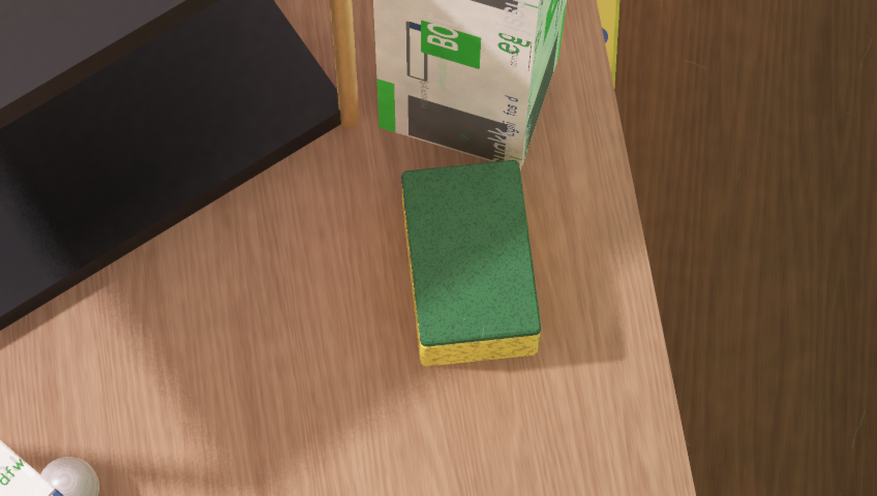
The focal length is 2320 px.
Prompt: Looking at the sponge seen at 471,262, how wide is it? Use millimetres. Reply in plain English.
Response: Maybe 58 mm.

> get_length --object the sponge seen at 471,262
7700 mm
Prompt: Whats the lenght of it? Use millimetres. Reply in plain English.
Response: About 93 mm, going by the photo. Is 7700 mm a typo?

